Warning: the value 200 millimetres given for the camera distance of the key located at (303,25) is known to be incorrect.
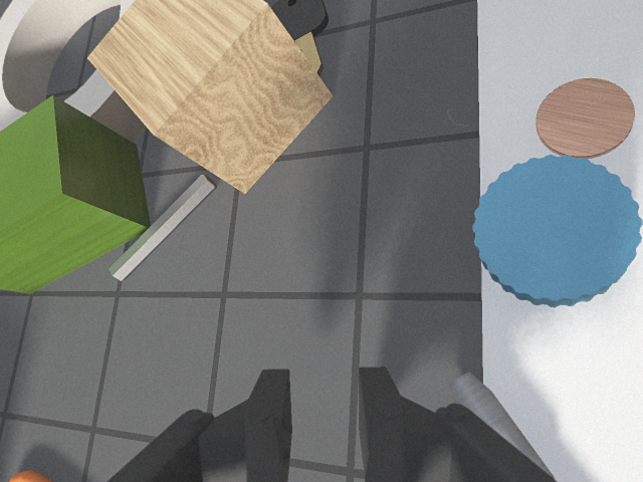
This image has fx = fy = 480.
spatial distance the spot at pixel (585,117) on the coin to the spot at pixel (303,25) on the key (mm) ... 111
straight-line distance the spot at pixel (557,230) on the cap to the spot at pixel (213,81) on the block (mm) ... 106
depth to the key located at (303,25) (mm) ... 192
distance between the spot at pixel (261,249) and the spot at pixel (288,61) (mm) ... 66
